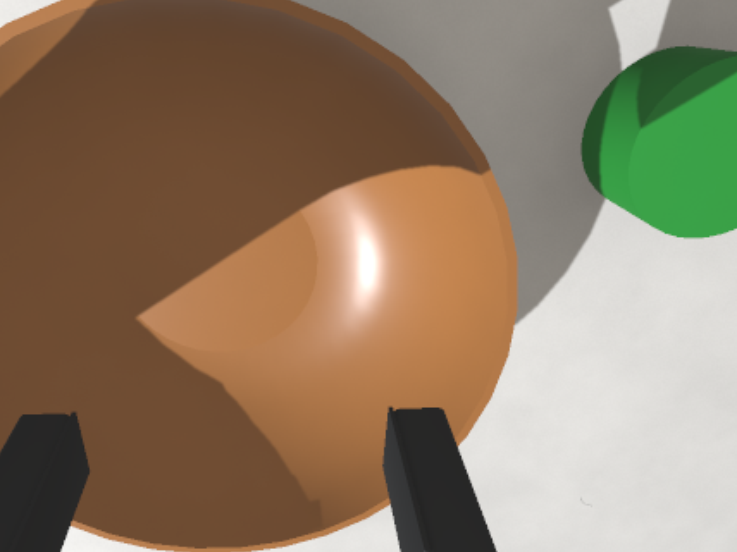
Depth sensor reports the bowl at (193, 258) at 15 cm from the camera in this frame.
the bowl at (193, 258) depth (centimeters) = 15
